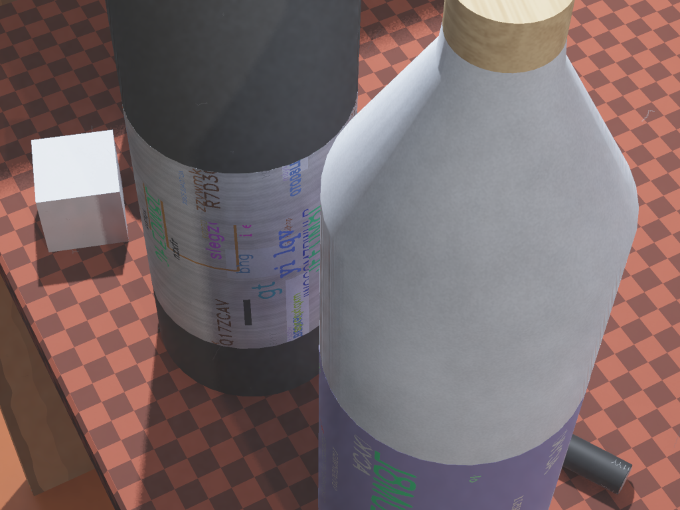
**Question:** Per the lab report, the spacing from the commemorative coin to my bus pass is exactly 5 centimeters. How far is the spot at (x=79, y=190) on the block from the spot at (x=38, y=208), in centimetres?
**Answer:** 2

